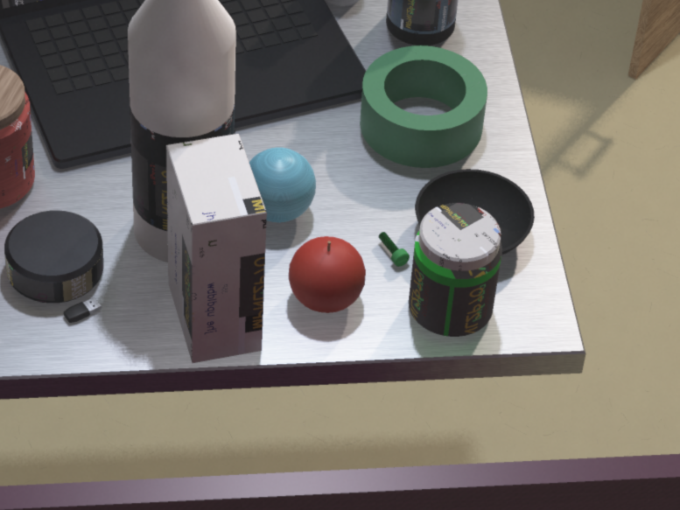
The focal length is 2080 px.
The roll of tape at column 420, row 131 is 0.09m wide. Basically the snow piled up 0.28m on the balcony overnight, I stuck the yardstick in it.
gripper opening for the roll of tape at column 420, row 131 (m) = 0.09
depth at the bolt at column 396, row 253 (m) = 1.46
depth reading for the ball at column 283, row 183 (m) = 1.46
